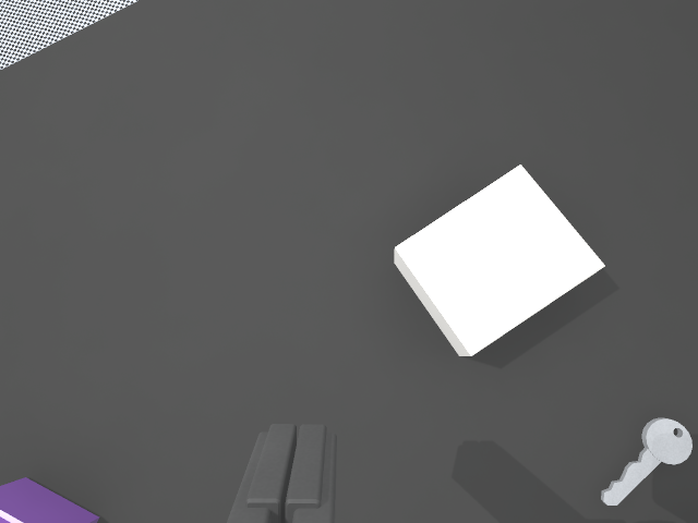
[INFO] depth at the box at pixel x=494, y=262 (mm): 186
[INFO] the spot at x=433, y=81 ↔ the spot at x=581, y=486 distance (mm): 218
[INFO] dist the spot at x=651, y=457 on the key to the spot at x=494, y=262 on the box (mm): 113
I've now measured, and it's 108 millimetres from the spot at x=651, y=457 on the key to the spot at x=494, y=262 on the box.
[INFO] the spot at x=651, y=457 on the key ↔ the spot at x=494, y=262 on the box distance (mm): 108
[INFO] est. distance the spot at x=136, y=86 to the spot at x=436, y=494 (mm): 267
